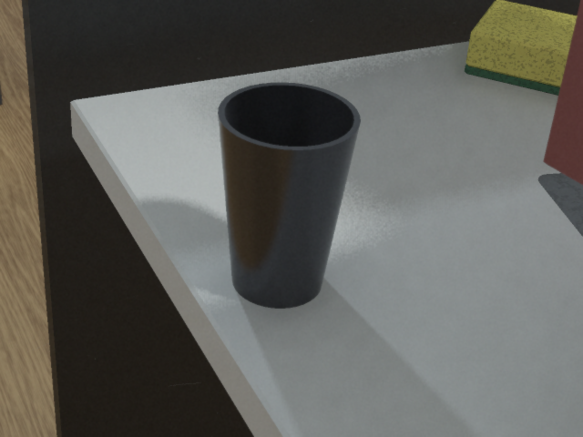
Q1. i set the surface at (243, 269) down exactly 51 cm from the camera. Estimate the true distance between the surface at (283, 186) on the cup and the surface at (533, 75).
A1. From the surface at (283, 186) on the cup to the surface at (533, 75) it is 33.4 cm.

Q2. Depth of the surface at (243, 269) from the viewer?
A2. The surface at (243, 269) sits 51 cm from the camera.

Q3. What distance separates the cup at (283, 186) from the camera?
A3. The distance between the lens and the cup at (283, 186) is 46.8 cm.

